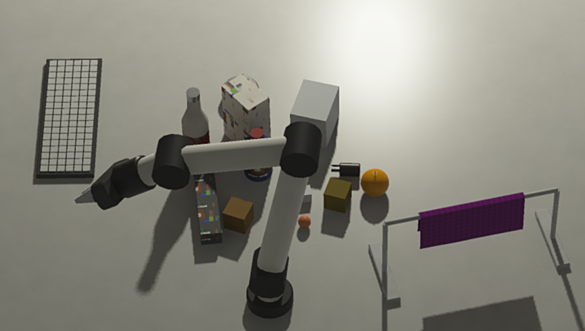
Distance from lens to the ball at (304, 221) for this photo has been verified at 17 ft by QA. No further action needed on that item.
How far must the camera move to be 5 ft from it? 12 ft.
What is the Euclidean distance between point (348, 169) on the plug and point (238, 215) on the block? 0.9 ft.
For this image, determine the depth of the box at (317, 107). 17.4 ft.
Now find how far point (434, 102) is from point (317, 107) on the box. 1 ft.
